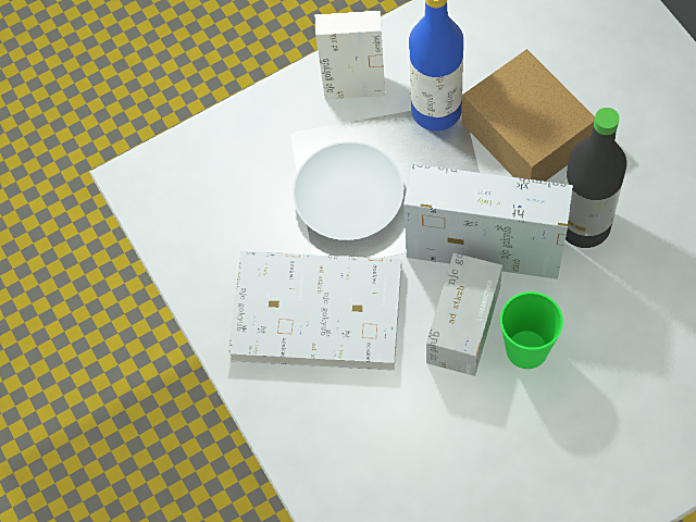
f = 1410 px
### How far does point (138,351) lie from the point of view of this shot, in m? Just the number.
2.75

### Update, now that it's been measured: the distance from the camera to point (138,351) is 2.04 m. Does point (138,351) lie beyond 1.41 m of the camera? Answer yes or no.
Yes.

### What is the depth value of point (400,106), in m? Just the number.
1.58

